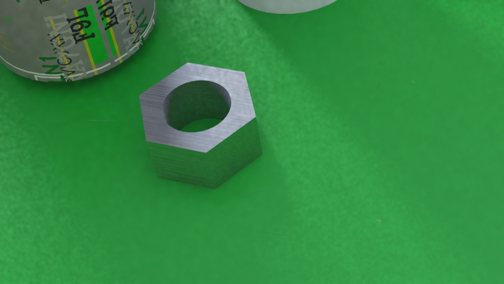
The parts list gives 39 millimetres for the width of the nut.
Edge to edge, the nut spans 39 millimetres.
